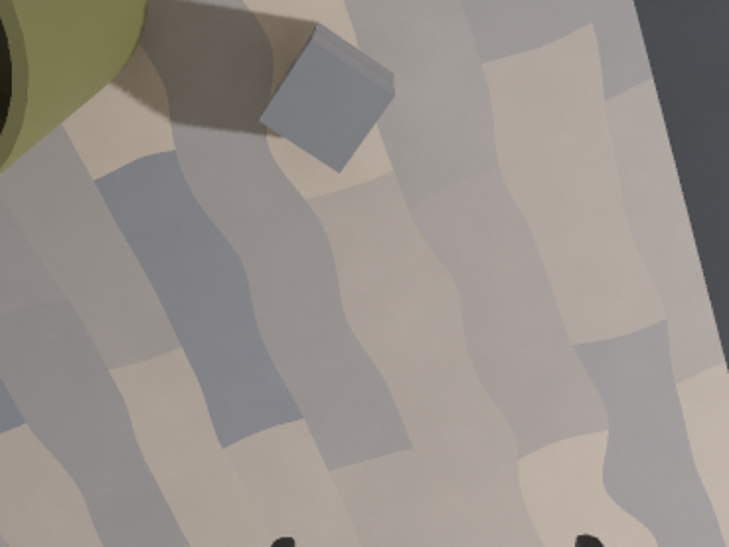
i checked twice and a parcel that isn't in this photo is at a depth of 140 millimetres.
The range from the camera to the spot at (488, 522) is 325 millimetres.
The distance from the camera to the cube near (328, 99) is 238 millimetres.
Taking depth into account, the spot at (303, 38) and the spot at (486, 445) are 146 millimetres apart.
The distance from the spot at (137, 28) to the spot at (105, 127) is 34 millimetres.
